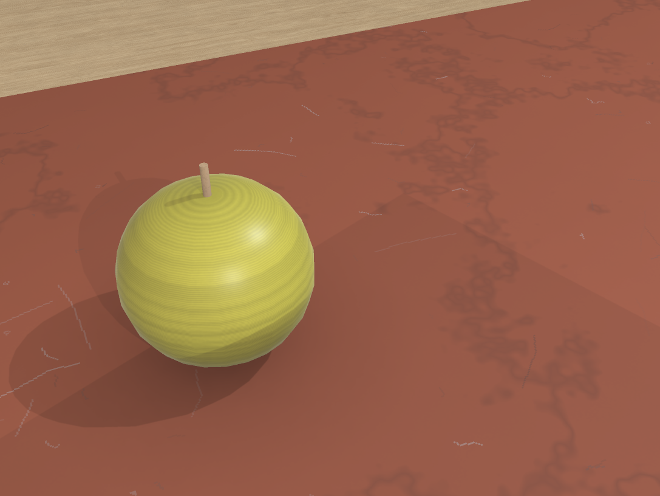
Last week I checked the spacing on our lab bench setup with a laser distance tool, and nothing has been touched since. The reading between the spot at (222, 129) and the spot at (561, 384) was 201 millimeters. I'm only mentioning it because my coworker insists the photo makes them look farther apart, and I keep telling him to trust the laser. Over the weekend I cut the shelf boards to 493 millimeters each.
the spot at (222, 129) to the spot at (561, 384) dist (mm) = 201
